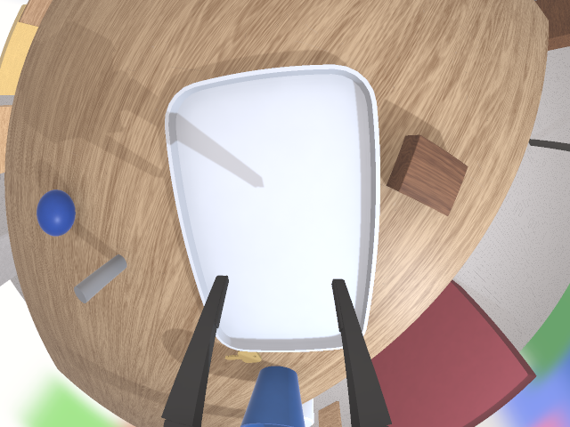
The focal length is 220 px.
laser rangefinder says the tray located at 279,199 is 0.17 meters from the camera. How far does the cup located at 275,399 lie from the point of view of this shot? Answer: About 0.182 meters.
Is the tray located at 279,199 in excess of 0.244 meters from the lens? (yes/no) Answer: No.
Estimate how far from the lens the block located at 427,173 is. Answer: About 0.136 meters.
